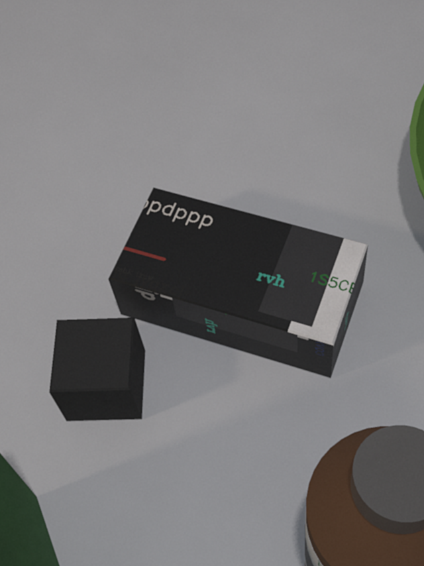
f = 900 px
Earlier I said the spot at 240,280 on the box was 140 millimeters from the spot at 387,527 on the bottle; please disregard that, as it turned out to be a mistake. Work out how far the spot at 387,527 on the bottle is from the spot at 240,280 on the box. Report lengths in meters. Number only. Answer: 0.157
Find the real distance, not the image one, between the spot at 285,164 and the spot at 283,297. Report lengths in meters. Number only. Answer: 0.107
